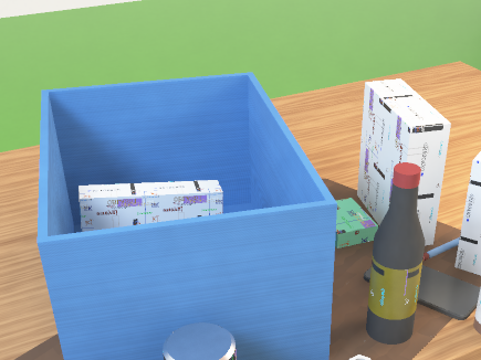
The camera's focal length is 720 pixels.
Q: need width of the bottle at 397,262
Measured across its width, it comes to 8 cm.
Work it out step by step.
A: Physical size = 8.0 cm (as stated)
No estimate is needed, so the answer is 8.0 cm.
